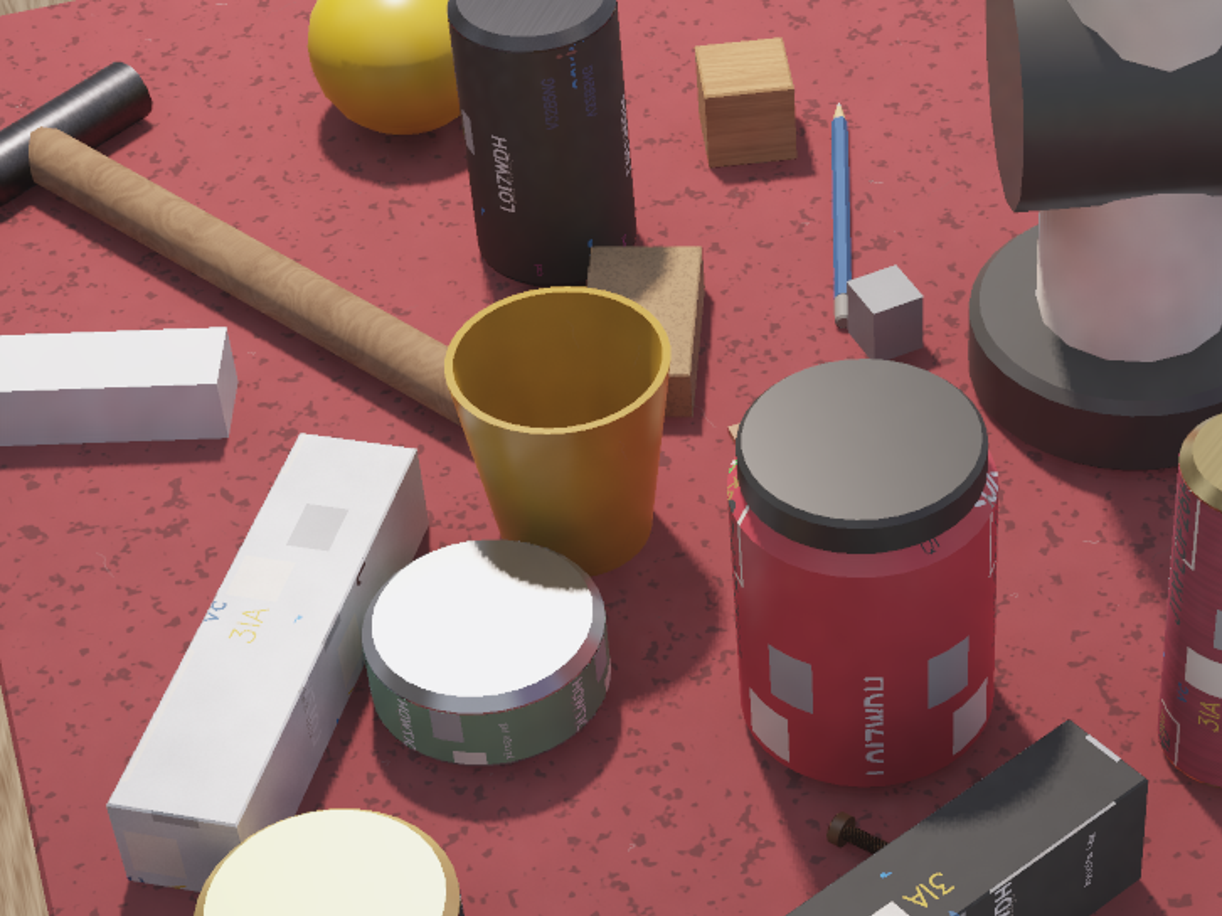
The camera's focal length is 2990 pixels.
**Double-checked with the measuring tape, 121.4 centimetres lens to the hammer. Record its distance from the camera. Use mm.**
1214

